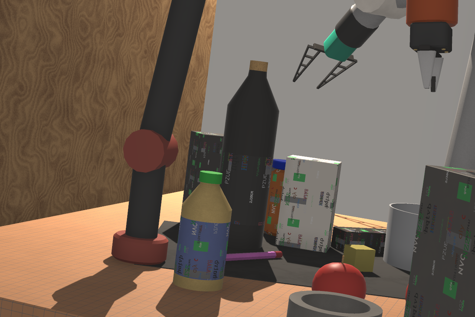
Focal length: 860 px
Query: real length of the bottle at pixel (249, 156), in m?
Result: My estimate is 0.31 m.
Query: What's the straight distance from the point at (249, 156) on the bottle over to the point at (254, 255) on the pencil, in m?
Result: Around 0.17 m, point to point.
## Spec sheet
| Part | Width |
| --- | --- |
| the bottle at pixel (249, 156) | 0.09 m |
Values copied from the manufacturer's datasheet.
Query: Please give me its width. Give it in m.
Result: 0.09 m
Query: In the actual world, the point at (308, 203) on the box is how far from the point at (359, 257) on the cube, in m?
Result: Straight line: 0.17 m.
